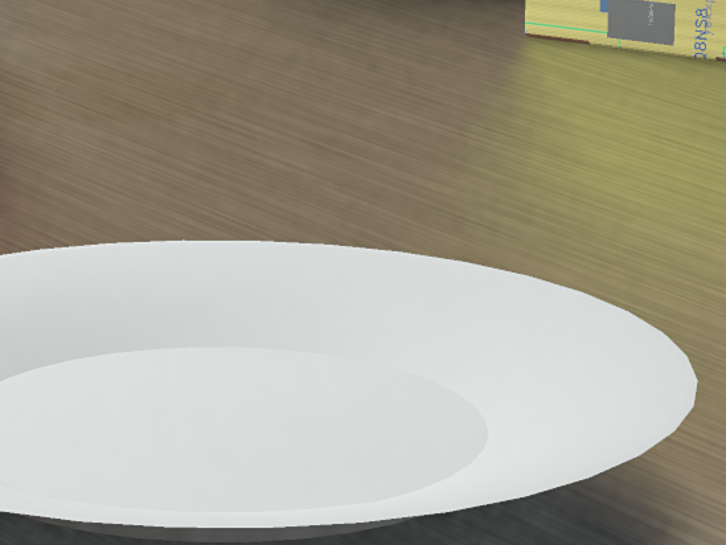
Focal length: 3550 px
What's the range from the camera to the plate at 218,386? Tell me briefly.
Estimated at 74 centimeters.
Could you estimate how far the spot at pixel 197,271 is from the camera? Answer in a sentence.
It's 79 centimeters away.
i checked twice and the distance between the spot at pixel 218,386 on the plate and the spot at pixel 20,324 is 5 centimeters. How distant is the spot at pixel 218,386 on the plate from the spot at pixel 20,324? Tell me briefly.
Using the given value, 5 centimeters.
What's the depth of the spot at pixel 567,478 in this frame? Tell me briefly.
65 centimeters from the camera.
